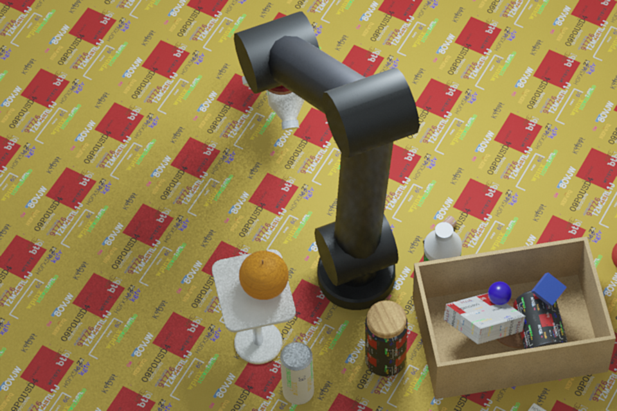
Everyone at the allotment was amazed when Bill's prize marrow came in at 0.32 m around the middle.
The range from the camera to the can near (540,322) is 3.31 m.
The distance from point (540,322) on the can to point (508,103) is 0.51 m.
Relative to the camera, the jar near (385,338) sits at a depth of 3.24 m.
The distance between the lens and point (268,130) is 3.63 m.
